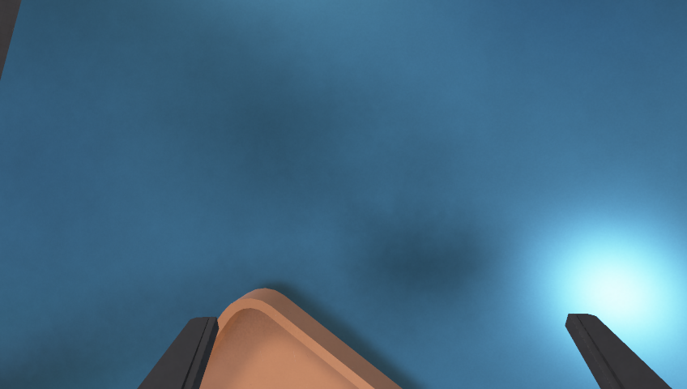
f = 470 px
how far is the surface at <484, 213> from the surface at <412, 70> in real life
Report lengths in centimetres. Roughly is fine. About 8 cm
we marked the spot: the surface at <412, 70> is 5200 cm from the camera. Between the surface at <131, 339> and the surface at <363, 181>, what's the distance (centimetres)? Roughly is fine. About 16 cm
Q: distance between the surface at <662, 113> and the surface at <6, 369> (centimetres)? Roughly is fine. About 38 cm
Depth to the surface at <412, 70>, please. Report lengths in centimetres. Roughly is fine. About 23 cm, going by the photo. Is 5200 cm a typo?
